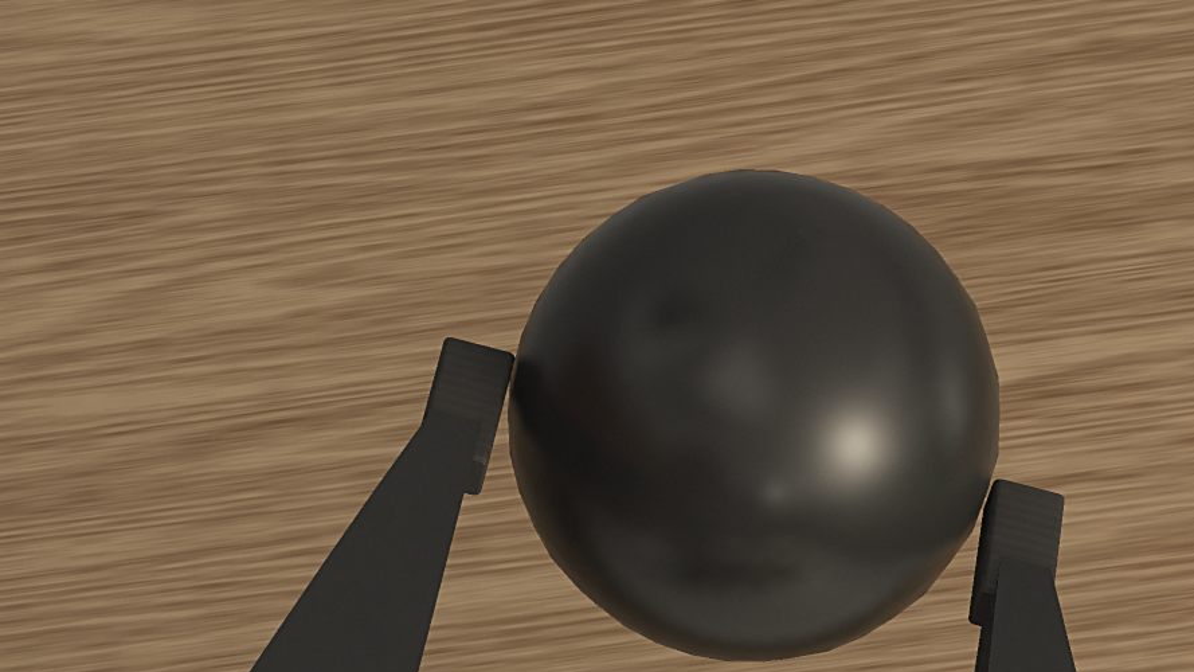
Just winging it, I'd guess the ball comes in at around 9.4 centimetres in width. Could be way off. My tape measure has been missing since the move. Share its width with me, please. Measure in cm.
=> 6.5
